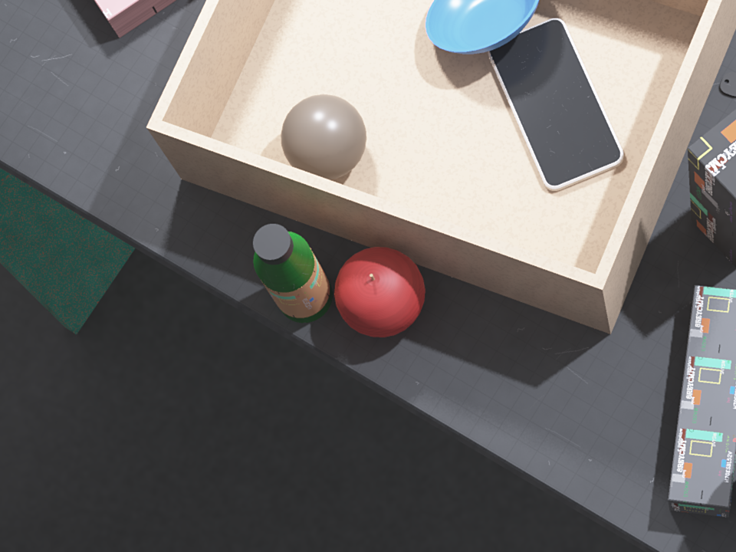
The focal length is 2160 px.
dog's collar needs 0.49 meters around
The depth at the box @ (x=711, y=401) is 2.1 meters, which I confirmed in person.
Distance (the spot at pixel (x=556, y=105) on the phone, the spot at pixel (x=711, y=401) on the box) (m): 0.4
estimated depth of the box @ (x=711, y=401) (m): 2.1
